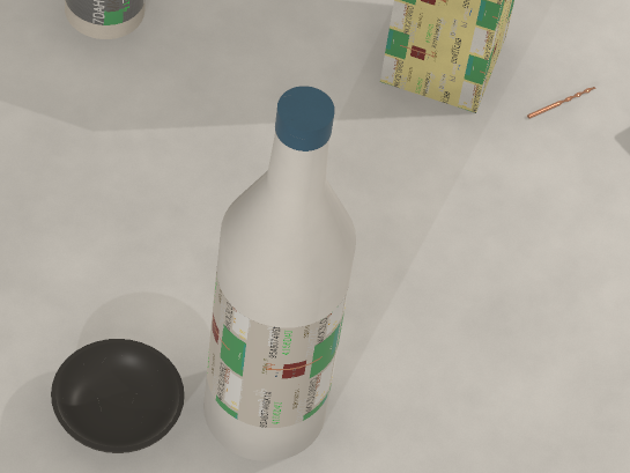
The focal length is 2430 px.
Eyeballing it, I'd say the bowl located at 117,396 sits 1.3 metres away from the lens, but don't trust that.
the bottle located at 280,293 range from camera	1.3 metres
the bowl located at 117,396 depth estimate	1.5 metres
